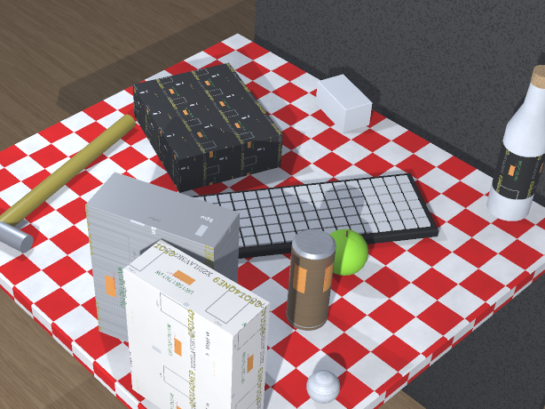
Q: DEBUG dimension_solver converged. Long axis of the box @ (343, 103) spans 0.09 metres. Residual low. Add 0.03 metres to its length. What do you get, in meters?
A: 0.12 metres
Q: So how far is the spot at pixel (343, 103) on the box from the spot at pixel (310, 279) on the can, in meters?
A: about 0.4 metres
